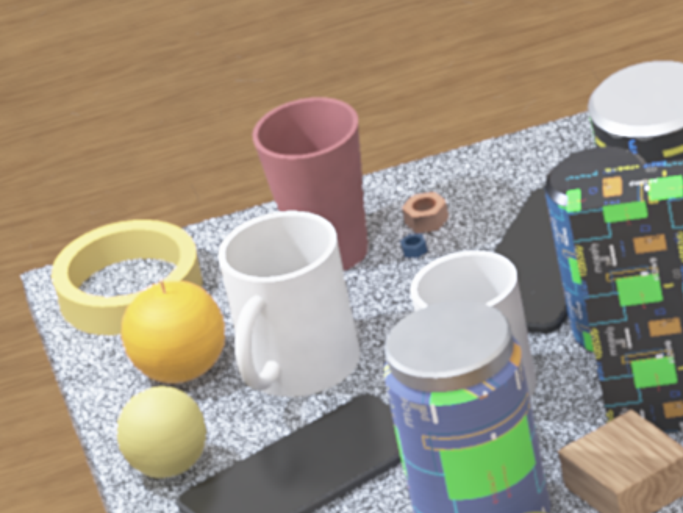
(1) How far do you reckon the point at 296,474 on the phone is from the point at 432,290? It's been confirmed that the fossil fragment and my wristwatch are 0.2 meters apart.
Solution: 0.15 meters
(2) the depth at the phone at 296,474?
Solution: 3.99 meters
